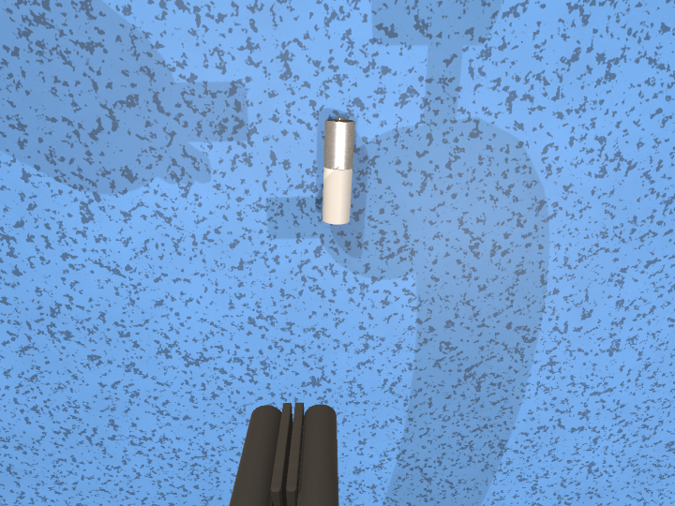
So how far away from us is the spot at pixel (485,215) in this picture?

Close to 22 cm.

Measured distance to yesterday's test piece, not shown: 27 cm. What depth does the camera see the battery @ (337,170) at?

Looks like 19 cm.

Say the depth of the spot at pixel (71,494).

That's 29 cm.

